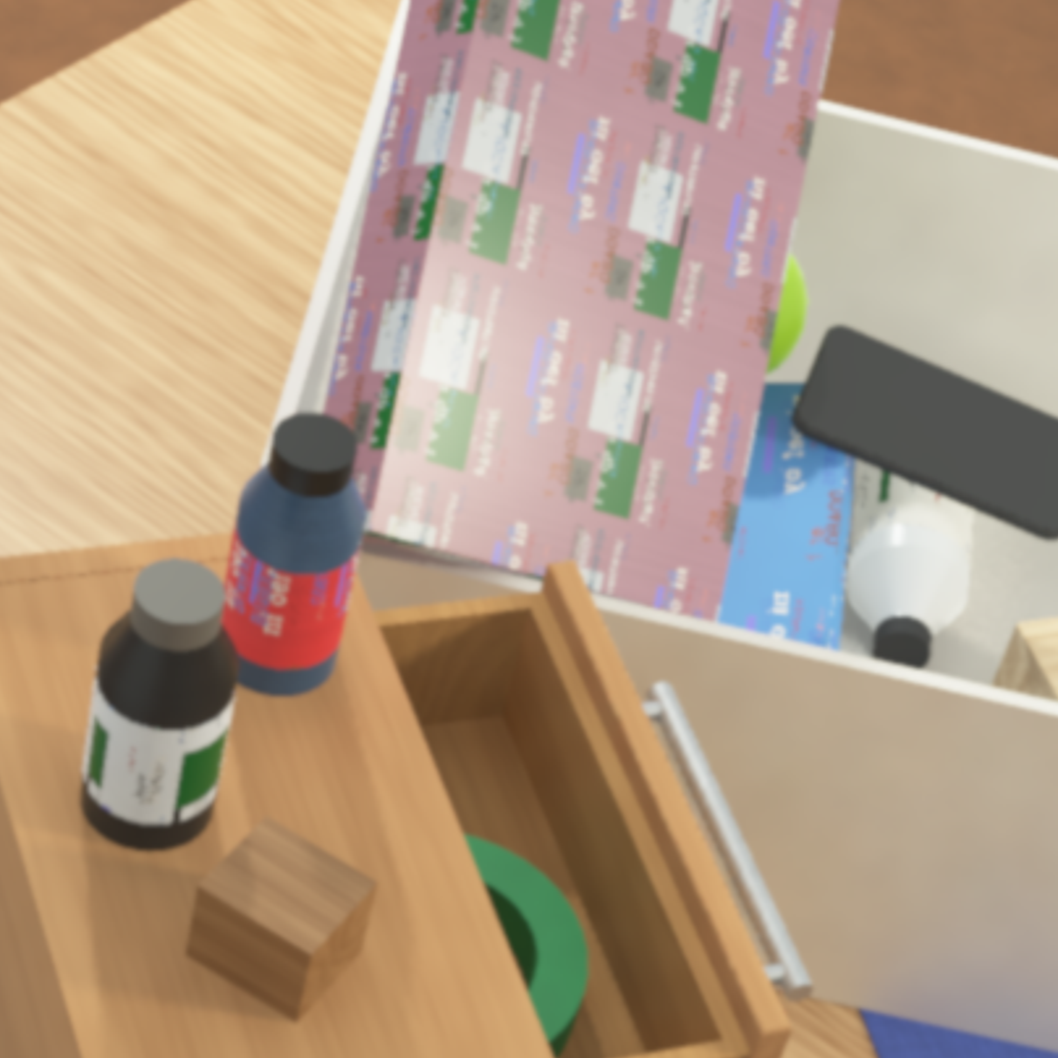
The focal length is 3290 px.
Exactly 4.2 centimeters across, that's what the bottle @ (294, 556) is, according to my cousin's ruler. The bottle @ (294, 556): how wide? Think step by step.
True size ≈ 4.2 cm, as given
So the width is 4.2 cm.
